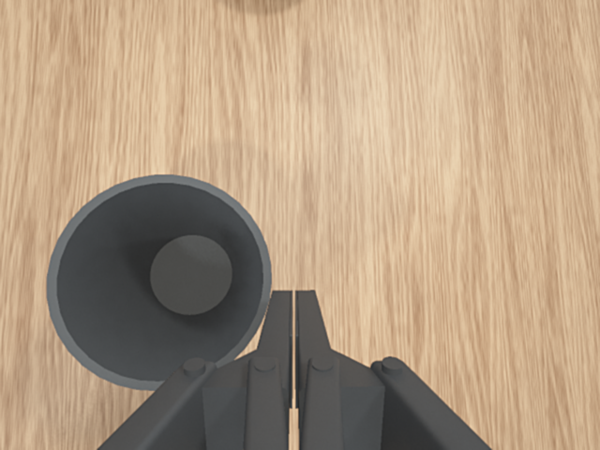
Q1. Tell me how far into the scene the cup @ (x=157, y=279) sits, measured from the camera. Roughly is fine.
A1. 20 cm

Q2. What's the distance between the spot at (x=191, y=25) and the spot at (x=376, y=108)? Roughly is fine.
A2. 13 cm

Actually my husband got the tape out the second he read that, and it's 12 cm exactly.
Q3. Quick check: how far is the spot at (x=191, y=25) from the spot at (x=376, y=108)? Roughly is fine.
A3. 12 cm

